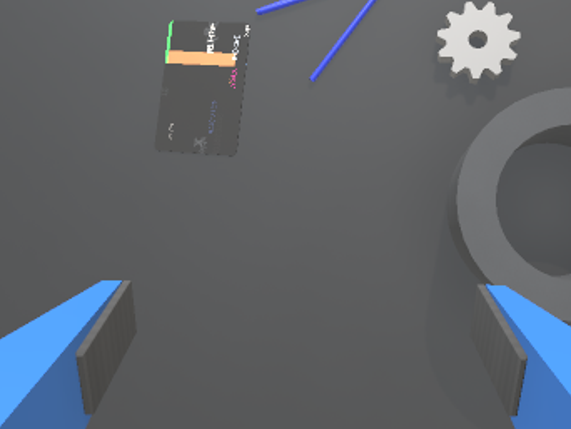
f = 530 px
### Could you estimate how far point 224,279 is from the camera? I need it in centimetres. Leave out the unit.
32.6

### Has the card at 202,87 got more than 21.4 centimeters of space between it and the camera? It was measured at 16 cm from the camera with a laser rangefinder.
No

